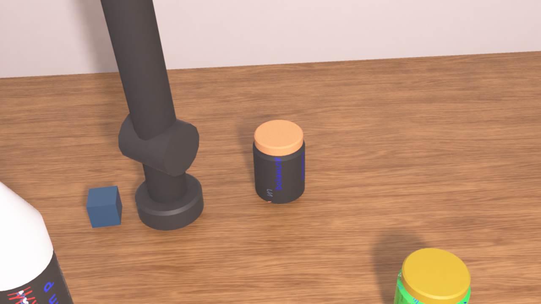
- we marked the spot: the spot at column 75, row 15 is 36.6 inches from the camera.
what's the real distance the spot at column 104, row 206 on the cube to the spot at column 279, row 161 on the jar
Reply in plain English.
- Measured point to point, the spot at column 104, row 206 on the cube and the spot at column 279, row 161 on the jar are 8.1 inches apart.
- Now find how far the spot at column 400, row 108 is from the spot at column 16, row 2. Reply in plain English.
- The vector from the spot at column 16, row 2 to the spot at column 400, row 108 has a length of 23.6 inches.
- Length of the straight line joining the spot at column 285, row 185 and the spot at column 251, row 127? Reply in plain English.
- Taking depth into account, the spot at column 285, row 185 and the spot at column 251, row 127 are 6.9 inches apart.
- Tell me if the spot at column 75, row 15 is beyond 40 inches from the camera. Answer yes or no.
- No.
